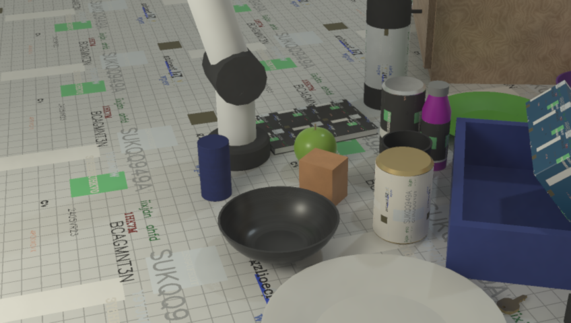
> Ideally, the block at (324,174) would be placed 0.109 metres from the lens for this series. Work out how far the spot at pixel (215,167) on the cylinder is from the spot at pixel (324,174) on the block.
I'd say 0.154 metres.
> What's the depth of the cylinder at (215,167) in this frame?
It's about 1.111 metres away.
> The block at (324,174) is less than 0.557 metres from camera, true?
No.
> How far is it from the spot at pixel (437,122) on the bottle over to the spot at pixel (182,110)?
Roughly 0.477 metres.
